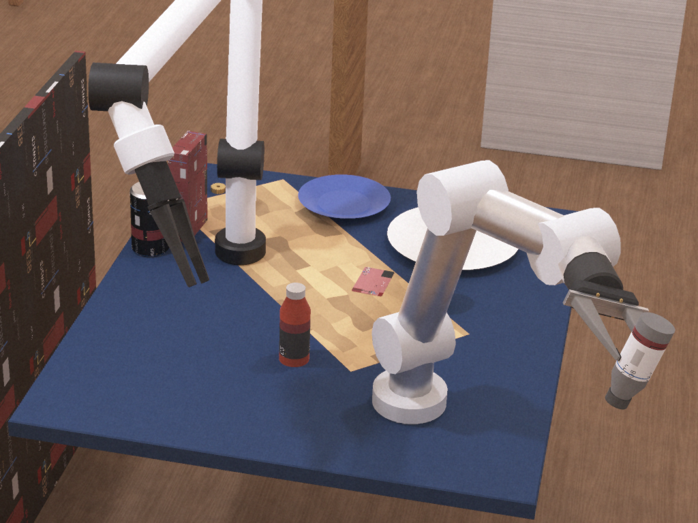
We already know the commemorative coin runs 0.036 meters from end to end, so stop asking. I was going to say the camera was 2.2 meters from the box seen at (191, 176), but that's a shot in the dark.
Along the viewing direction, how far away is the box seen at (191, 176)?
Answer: around 2.9 meters
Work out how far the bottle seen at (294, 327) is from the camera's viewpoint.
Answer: around 2.59 meters
